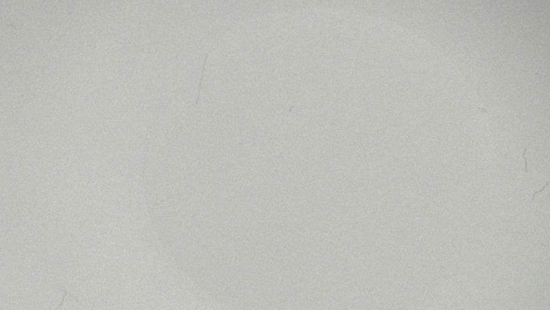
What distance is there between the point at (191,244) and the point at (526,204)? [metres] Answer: 0.071 metres
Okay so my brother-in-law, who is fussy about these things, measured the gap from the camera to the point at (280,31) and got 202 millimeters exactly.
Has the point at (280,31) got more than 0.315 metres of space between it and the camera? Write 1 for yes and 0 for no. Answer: 0
